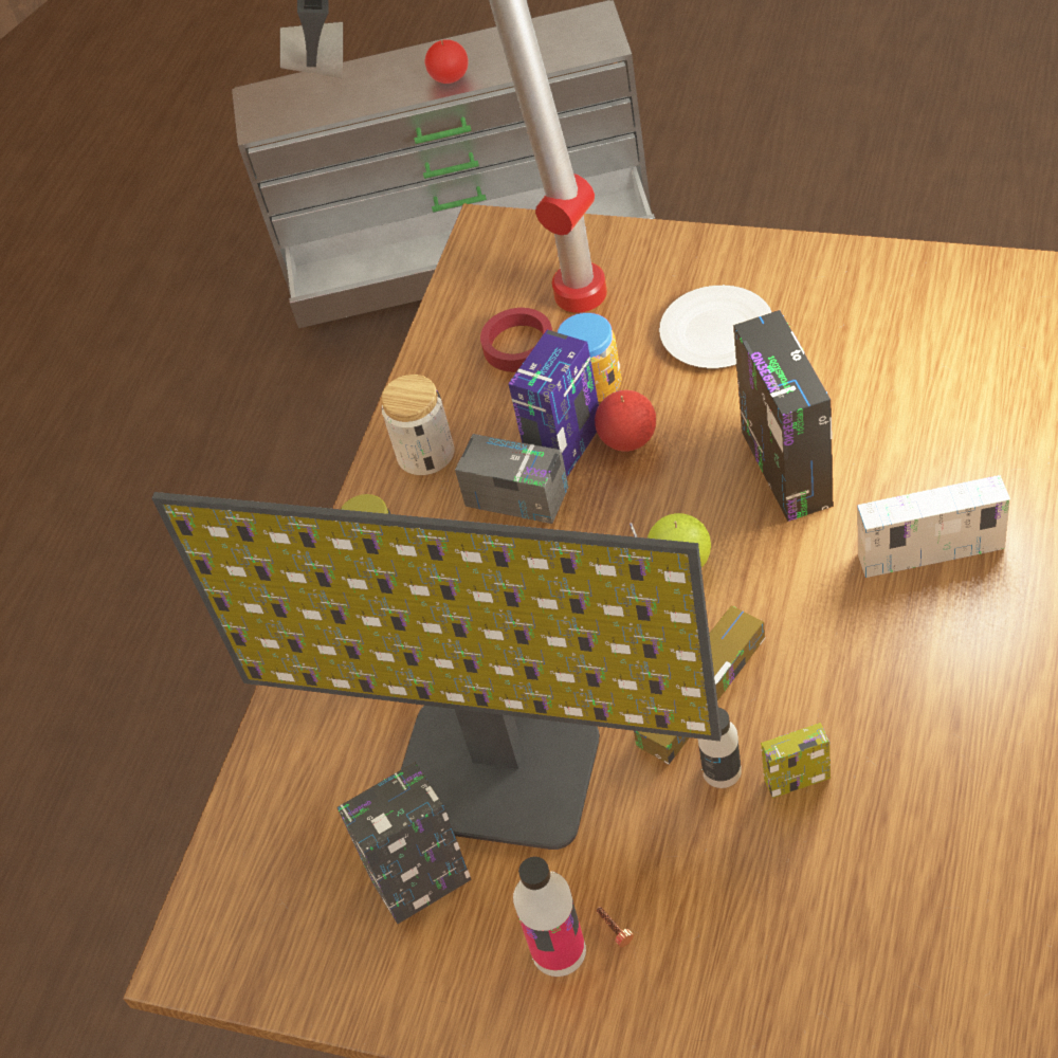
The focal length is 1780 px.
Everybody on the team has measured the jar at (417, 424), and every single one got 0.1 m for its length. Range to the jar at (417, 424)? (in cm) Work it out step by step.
Real size: about 10.0 cm (your figure)
Edges: (403, 377), (431, 472)
Size in pixels = sqrt((431 - 403)^2 + (472 - 377)^2) = 99 px
Distance = focal length * real size / size in pixels = 1780 * 10.0 / 99 = 179.8 cm
